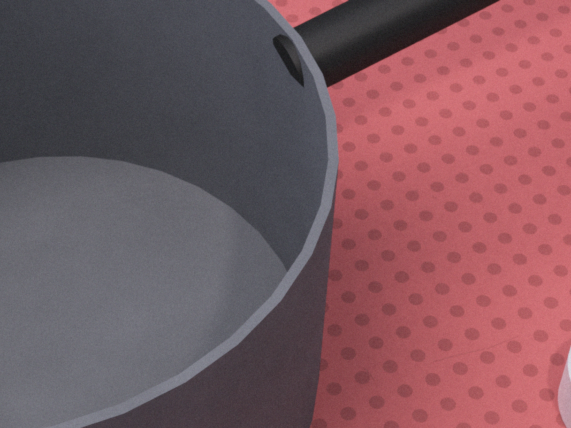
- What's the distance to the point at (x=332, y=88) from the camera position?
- 57.9 cm
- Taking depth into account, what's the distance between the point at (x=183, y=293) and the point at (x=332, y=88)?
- 12.1 cm
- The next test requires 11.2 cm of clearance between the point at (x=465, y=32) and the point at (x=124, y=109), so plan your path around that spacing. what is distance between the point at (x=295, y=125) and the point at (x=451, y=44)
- 16.3 cm
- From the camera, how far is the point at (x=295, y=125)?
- 45.3 cm
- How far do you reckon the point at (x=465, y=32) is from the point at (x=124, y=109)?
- 16.1 cm
